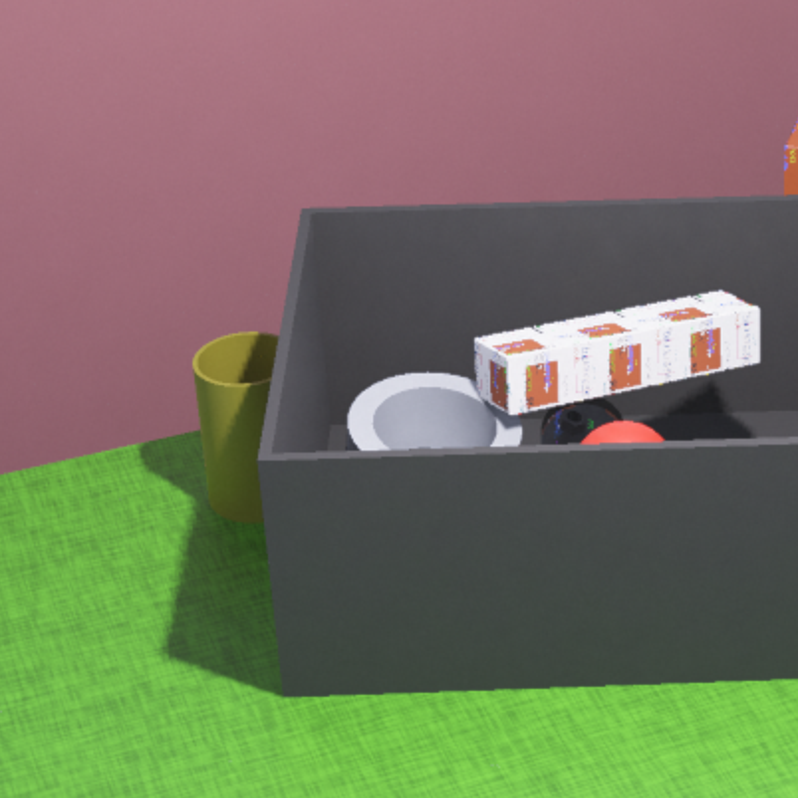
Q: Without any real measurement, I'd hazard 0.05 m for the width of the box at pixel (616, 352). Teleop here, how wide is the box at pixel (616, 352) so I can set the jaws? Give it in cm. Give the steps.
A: Distance from the camera ≈ 161.5 cm
Opposite edges: (609, 312), (625, 389)
Size in pixels = sqrt((625 - 609)^2 + (389 - 312)^2) = 79 px
Focal length ≈ 2600 px
Physical size = distance from the camera * size in pixels / focal length = 161.5 * 79 / 2600 = 4.9 cm
